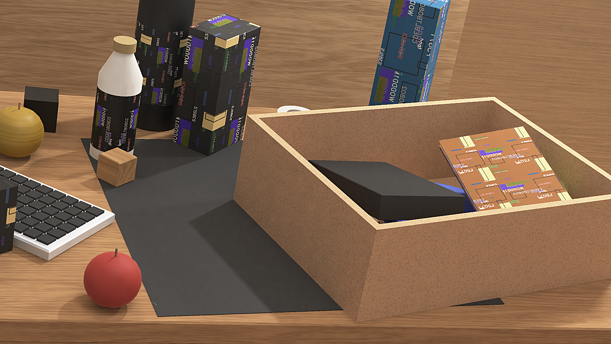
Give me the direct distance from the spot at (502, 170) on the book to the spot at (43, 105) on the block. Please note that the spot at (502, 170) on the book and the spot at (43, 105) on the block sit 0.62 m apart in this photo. 0.62 m
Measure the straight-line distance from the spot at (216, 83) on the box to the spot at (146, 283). 0.38 m
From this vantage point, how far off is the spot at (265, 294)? 1.57 m
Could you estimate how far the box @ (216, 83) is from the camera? 1.83 m
